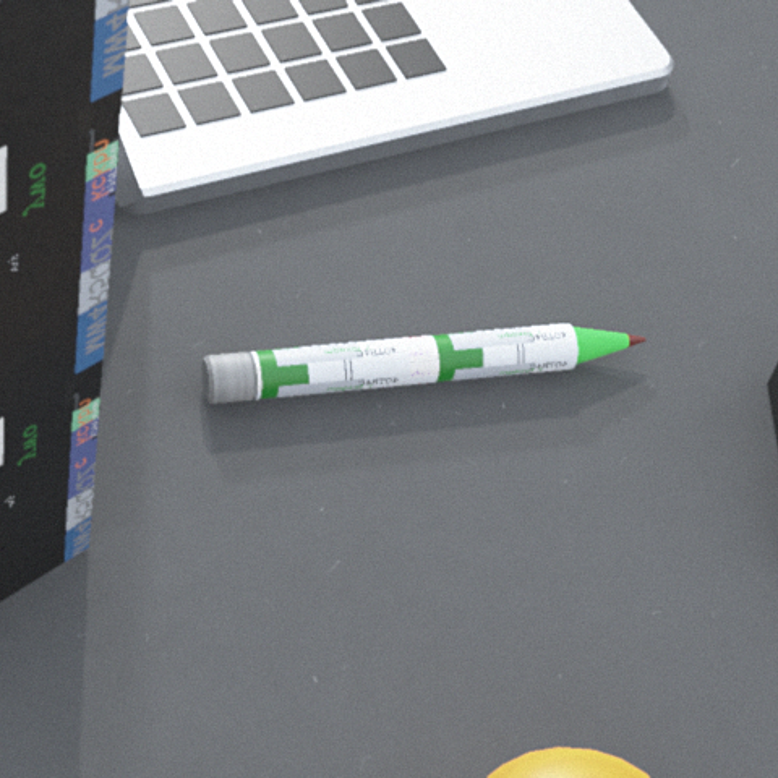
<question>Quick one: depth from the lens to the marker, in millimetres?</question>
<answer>It's about 578 millimeters away.</answer>
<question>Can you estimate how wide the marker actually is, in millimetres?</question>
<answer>That'd be about 13 millimeters.</answer>
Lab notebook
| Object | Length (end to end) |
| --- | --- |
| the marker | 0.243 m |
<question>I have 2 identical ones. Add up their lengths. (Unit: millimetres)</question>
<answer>That comes to 486 millimeters.</answer>
